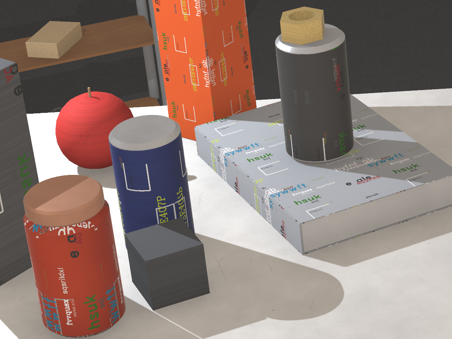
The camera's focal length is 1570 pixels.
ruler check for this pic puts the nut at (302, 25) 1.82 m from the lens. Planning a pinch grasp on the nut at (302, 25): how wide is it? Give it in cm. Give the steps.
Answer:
Depth ≈ 182.0 cm (from the question)
Endpoints: (280, 27), (324, 23)
Apparent span = √((324 − 280)² + (27 − 23)²) = 44 px
True span = depth × apparent span ÷ focal length = 182.0 × 44 ÷ 1570 = 5.1 cm
